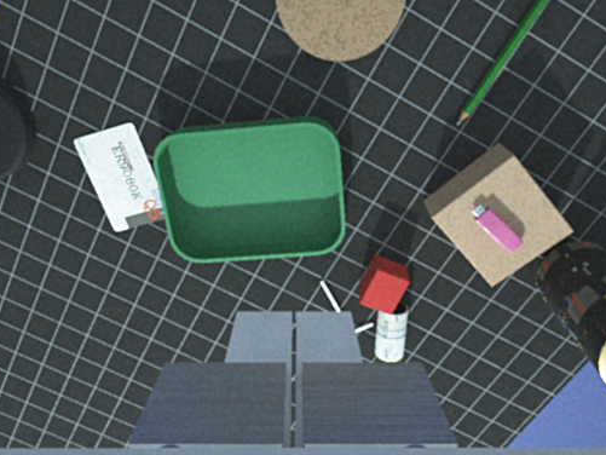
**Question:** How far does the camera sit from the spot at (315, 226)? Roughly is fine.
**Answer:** 17 in

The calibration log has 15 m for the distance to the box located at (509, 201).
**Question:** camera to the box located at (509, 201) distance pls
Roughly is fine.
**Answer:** 15 m can't be right. It looks like about 15 in.

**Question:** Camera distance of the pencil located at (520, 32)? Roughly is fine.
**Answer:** 15 in

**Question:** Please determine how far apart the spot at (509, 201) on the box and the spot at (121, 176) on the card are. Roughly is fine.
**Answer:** 12 in

